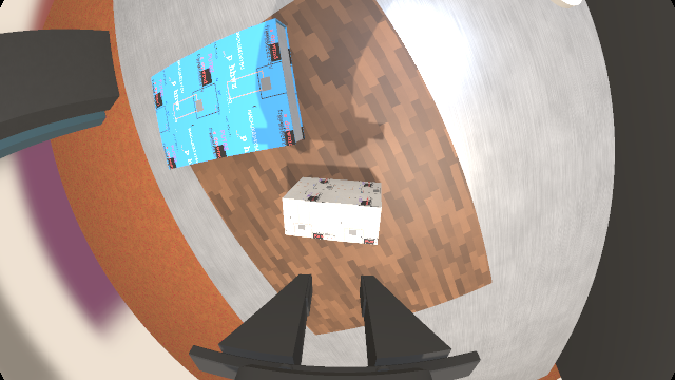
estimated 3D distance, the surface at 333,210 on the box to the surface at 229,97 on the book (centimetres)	17.3
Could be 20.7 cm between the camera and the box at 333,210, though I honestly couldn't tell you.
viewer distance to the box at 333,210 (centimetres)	22.5
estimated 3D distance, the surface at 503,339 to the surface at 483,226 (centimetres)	32.3
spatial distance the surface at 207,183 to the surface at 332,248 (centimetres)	21.1
